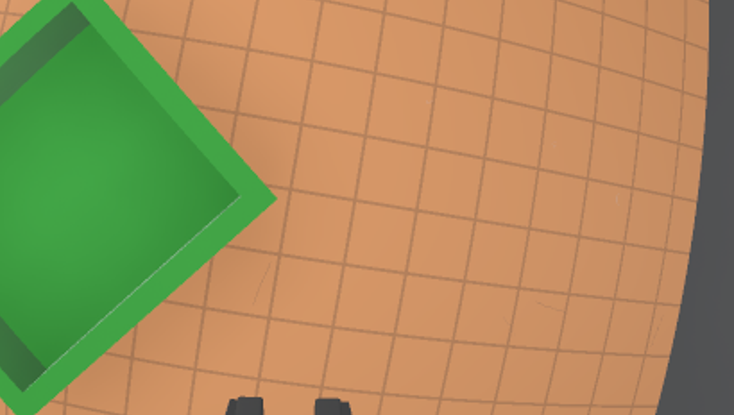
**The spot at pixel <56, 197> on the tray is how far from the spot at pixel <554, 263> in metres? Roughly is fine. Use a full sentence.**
Between the spot at pixel <56, 197> on the tray and the spot at pixel <554, 263>, the distance is 0.19m.

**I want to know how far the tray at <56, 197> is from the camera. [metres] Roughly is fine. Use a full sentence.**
The depth of the tray at <56, 197> is 0.2m.

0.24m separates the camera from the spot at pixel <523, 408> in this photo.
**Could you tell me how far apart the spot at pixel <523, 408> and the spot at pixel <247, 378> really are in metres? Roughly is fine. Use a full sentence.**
A string stretched from the spot at pixel <523, 408> to the spot at pixel <247, 378> would measure 0.11m.

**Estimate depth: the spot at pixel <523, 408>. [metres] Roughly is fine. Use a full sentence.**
Along the camera's viewing axis, the spot at pixel <523, 408> is 0.24m out.

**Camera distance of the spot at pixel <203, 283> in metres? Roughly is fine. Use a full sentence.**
Seen from the camera, the spot at pixel <203, 283> lies at a depth of 0.21m.

